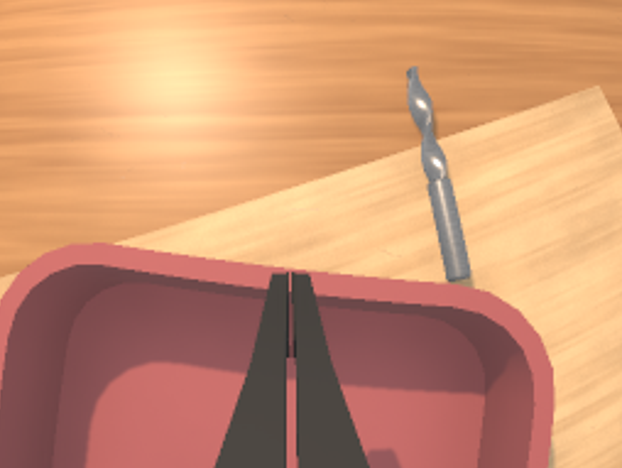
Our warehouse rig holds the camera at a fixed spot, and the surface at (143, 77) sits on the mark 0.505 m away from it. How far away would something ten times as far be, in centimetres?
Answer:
505
